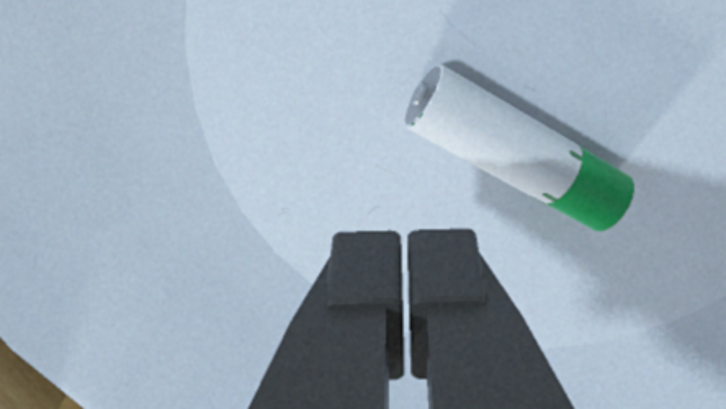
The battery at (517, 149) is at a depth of 135 mm.
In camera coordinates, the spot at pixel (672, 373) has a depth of 182 mm.
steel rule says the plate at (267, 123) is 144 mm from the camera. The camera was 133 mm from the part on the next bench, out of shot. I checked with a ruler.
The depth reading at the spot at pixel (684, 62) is 134 mm.
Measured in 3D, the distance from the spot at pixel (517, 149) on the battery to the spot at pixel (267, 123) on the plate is 52 mm.
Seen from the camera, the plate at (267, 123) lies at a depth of 144 mm.
